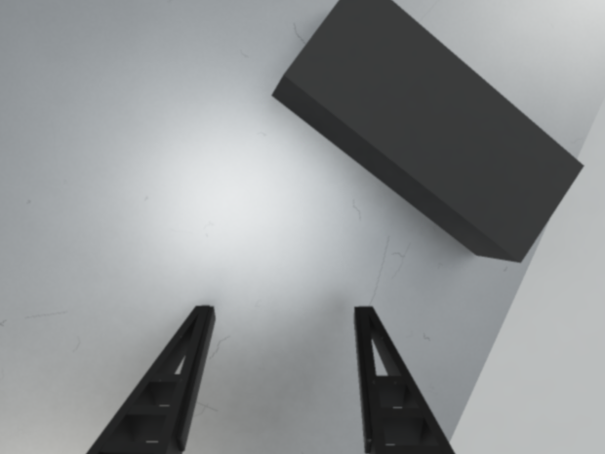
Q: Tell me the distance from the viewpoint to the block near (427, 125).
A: 138 mm
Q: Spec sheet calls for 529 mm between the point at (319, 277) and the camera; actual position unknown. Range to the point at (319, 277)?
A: 159 mm
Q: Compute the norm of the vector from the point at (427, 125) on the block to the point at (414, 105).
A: 7 mm
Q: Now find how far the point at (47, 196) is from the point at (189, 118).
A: 46 mm
